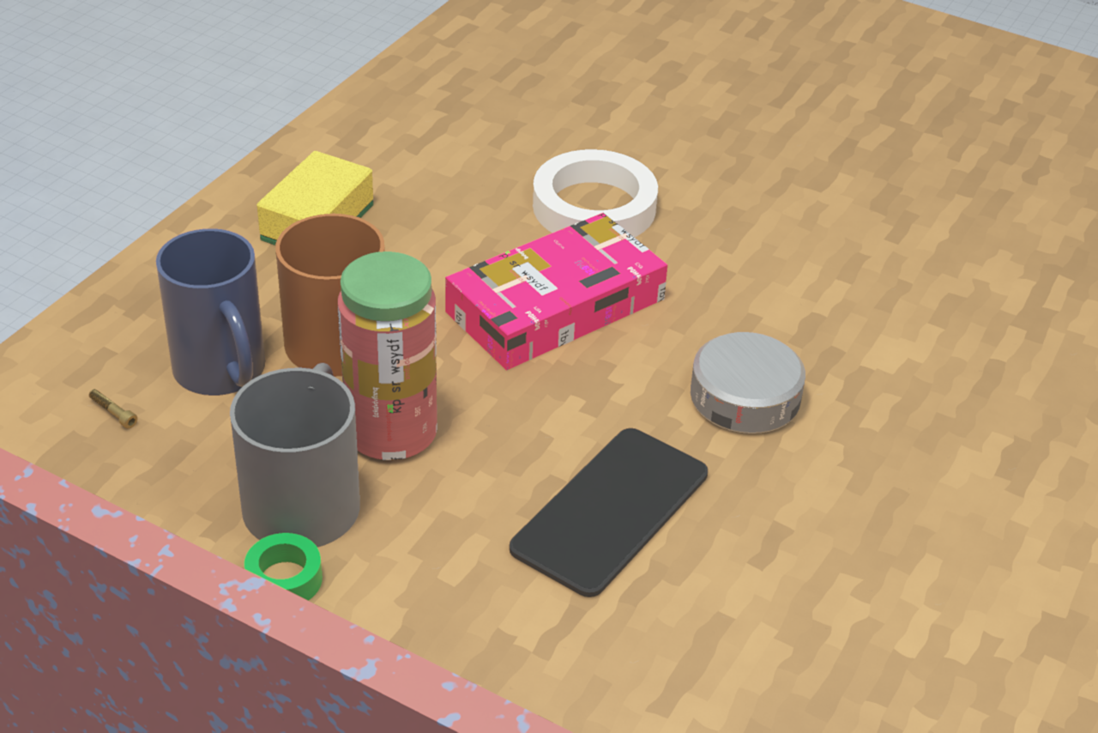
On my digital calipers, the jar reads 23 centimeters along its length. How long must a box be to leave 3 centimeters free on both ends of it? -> 29 centimeters
